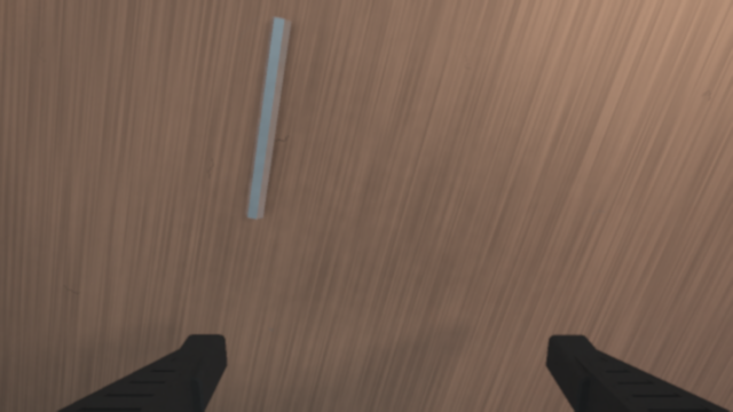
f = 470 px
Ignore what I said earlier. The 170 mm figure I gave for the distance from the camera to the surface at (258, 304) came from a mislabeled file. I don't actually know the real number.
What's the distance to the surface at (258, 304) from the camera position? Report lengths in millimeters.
154 mm.

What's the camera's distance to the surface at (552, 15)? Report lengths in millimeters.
126 mm.

